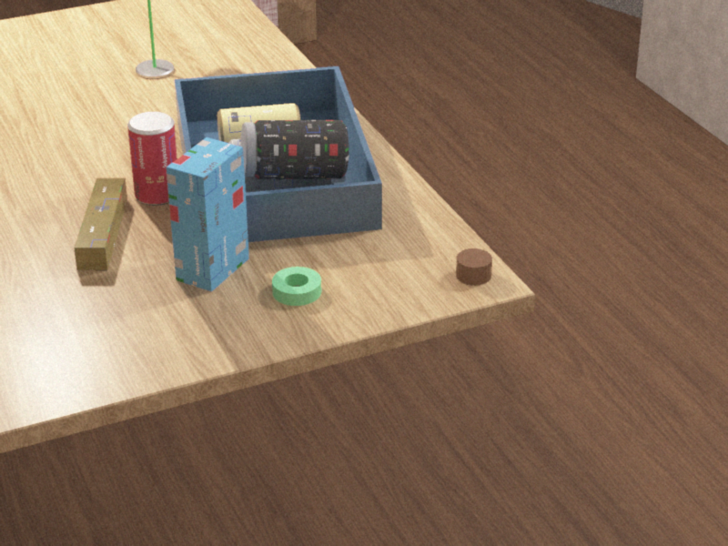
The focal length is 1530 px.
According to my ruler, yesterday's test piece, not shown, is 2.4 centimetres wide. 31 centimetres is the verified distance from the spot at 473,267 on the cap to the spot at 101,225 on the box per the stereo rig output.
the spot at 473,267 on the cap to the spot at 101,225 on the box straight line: 31 centimetres
